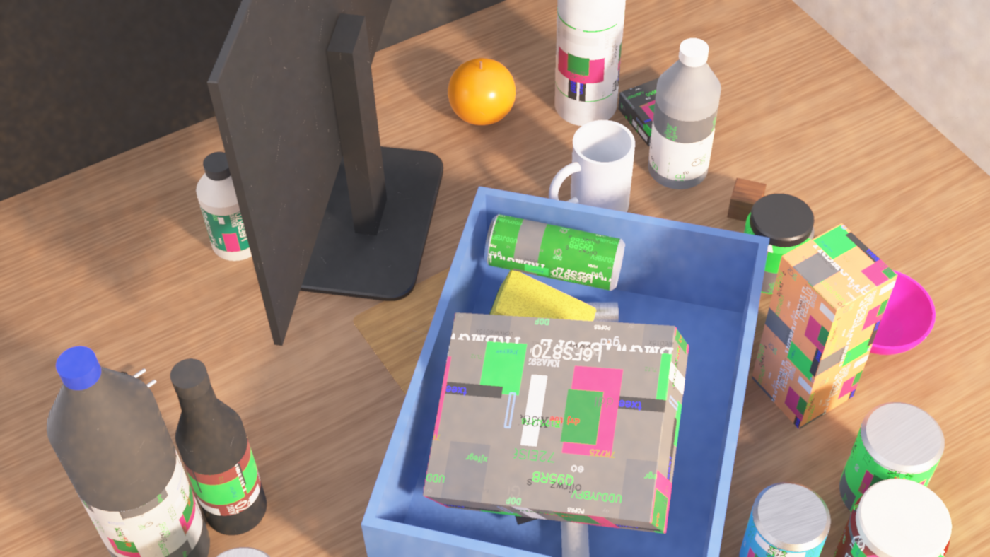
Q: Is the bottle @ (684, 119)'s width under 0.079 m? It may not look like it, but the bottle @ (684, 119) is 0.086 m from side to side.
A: no
